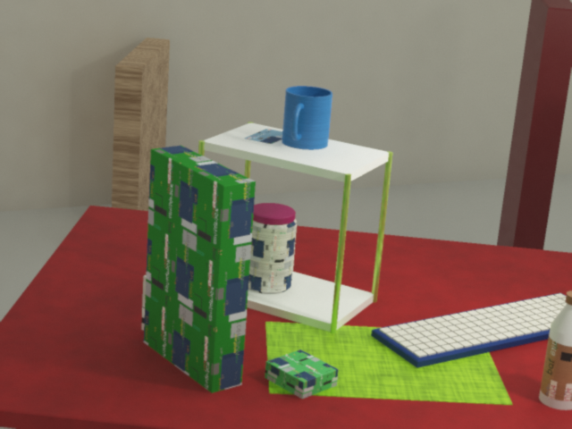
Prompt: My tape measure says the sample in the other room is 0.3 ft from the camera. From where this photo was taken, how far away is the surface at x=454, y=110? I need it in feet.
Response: 16.5 ft

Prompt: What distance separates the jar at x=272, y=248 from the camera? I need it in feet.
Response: 6.8 ft

